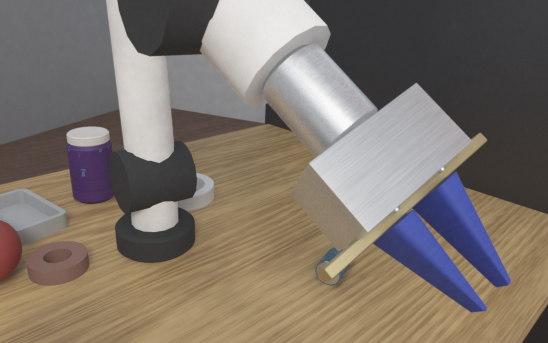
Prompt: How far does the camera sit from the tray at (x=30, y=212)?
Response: Approximately 26.4in

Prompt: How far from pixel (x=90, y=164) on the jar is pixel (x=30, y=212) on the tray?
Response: Approximately 4.5in

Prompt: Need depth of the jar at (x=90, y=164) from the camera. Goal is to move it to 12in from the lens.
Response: Approximately 26.8in

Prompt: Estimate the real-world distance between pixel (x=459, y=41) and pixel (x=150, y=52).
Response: Approximately 27.6in

